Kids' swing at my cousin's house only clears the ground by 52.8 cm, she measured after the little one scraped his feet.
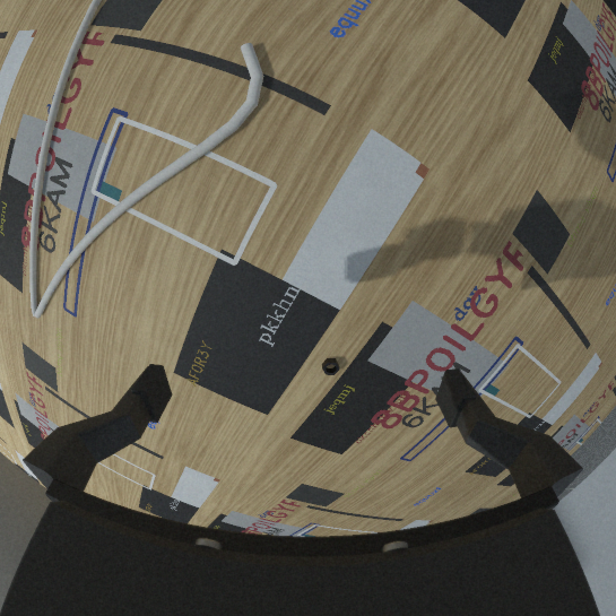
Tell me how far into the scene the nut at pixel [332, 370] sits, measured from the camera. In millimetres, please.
The depth is 178 millimeters.

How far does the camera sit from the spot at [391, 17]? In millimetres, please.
I'd say 92 millimeters.

